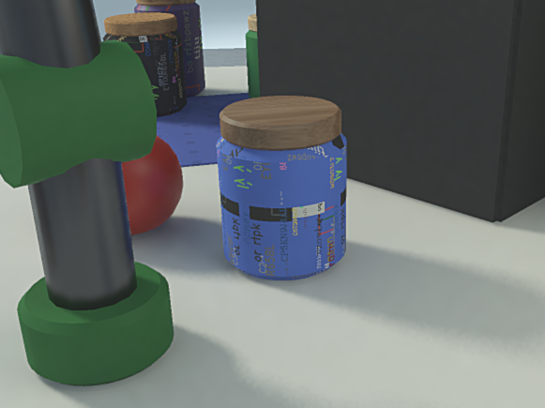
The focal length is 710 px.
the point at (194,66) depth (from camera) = 0.862 m.
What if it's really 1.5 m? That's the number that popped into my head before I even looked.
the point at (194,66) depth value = 0.862 m.
